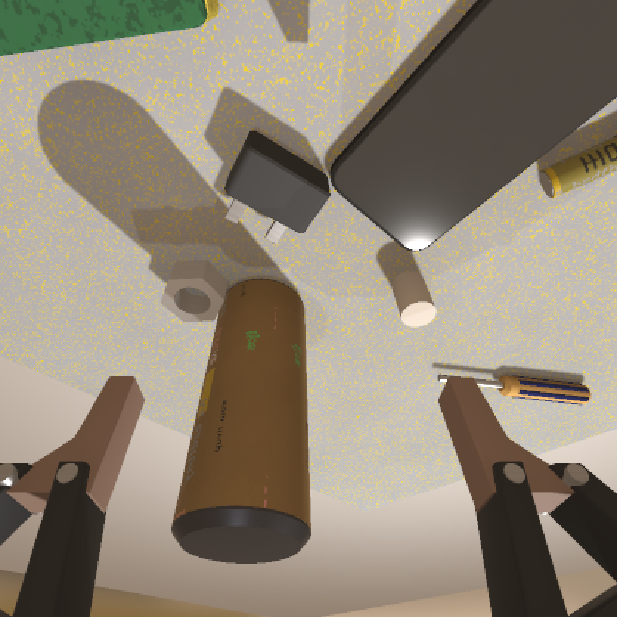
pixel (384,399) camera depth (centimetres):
30.9
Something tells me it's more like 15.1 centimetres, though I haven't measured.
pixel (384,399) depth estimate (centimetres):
30.9
